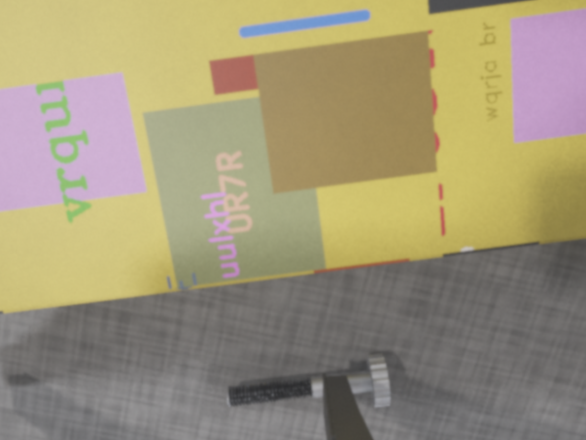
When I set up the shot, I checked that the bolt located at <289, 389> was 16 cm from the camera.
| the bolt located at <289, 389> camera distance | 16 cm |
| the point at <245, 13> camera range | 12 cm |
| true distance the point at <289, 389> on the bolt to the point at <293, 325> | 2 cm |
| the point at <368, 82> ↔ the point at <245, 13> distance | 3 cm |
